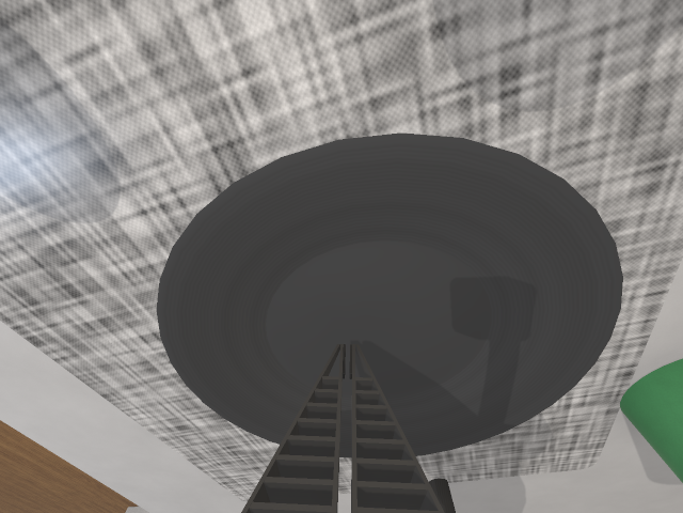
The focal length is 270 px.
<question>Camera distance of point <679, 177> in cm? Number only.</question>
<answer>11.3</answer>
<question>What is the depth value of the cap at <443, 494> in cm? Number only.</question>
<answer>26.5</answer>
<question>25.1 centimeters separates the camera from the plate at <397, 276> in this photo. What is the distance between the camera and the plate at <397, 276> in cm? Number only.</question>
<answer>25.1</answer>
